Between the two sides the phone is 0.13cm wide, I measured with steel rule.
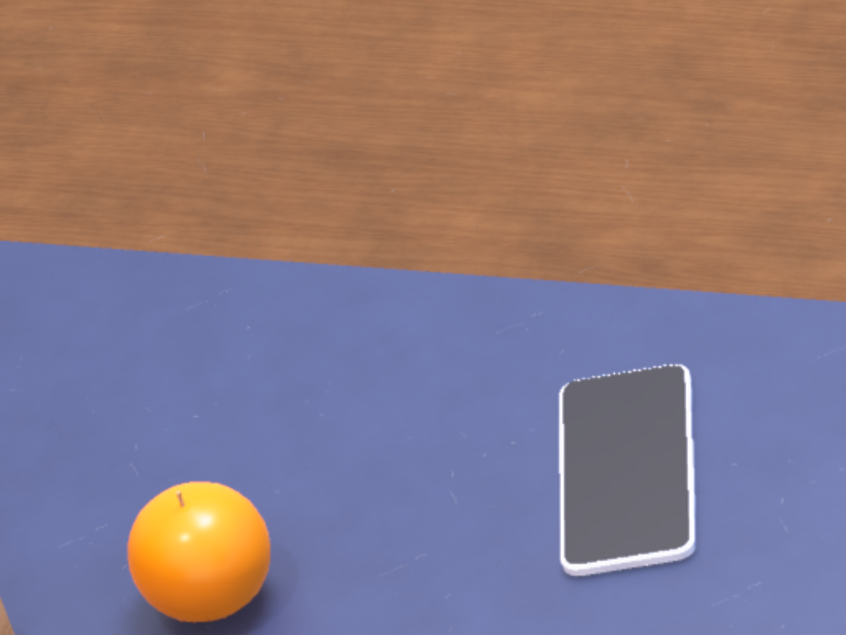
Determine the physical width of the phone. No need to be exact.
I think there's been a mix-up: it looks like 7cm, not 0.13cm.
